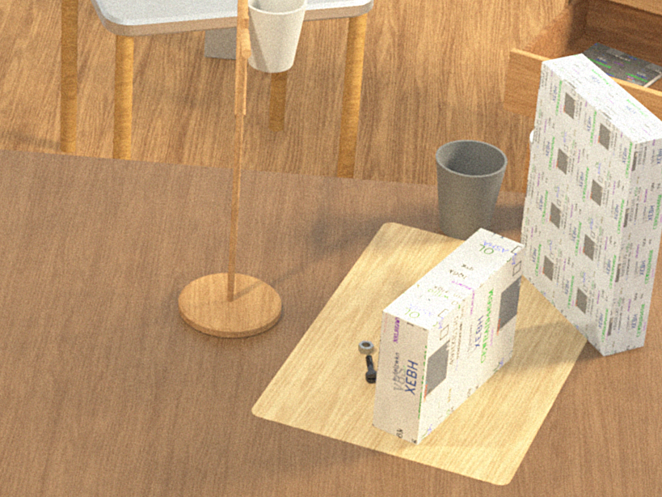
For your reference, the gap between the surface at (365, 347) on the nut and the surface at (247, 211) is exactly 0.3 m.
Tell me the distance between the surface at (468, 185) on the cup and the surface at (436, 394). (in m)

I get 0.36 m.

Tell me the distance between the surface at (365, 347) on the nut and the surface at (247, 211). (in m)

0.3 m, going by the figure you gave.

